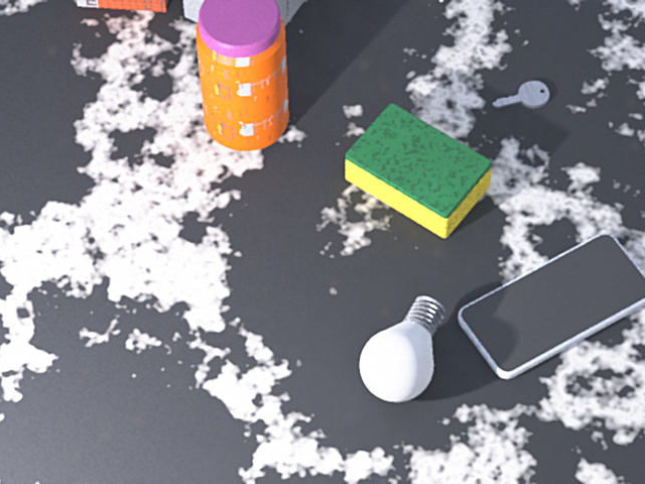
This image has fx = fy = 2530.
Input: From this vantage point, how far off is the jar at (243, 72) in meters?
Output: Roughly 1.96 meters from the viewpoint.
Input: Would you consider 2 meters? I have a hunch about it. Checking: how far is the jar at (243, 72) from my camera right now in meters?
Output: Depth: 1.96 meters.
